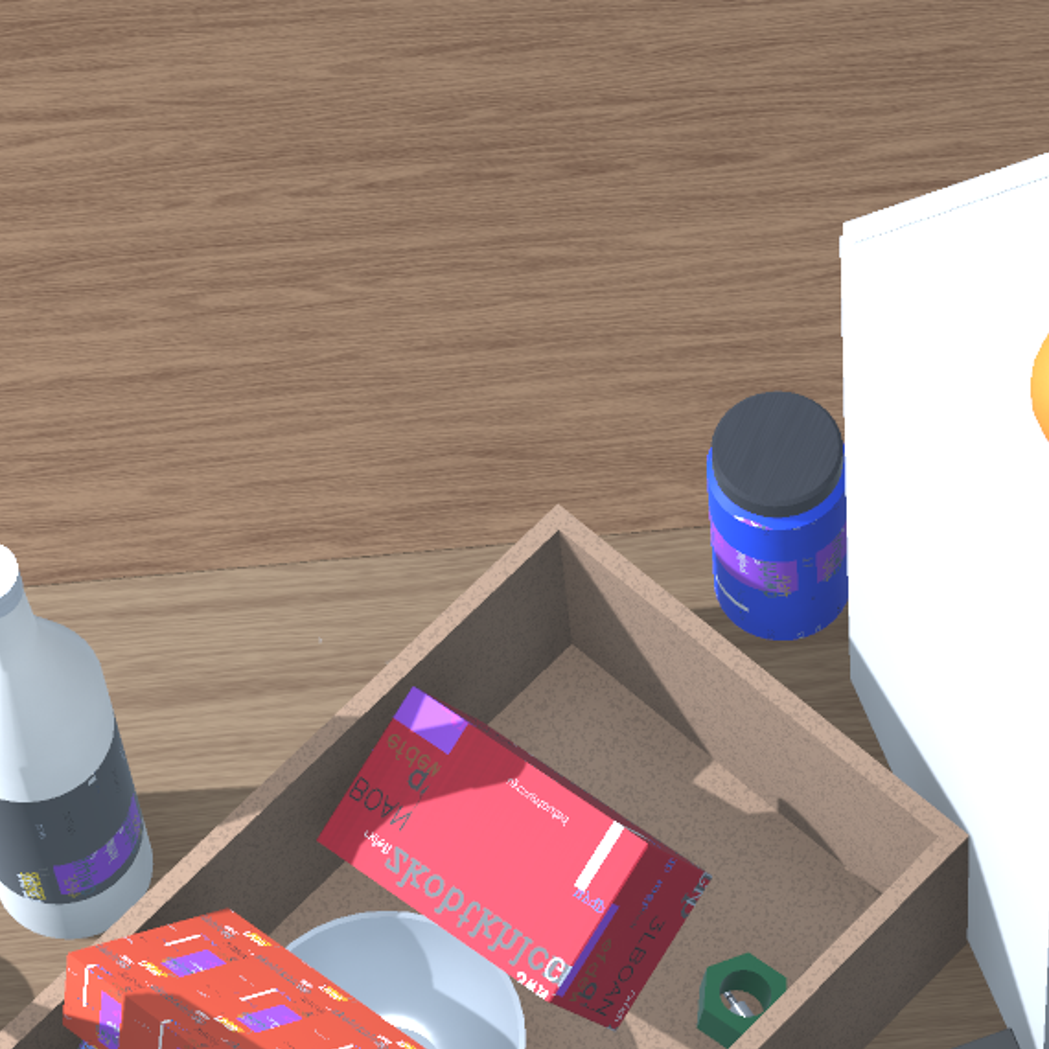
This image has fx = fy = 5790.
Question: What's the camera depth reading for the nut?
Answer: 2.73 m

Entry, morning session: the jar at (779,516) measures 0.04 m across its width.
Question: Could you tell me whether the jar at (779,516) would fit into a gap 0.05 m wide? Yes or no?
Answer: yes

